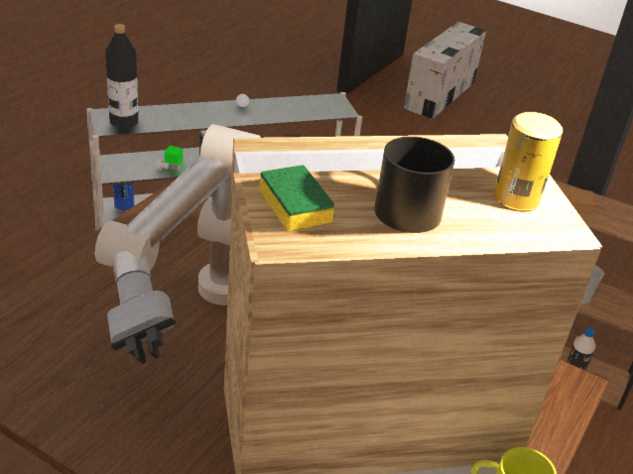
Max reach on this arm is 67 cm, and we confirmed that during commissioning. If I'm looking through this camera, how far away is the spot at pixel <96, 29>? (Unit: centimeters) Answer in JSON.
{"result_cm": 473.8}

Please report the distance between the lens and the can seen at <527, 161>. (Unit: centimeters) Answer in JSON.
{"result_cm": 111.2}

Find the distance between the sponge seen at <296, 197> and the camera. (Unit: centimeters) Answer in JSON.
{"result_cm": 108.2}

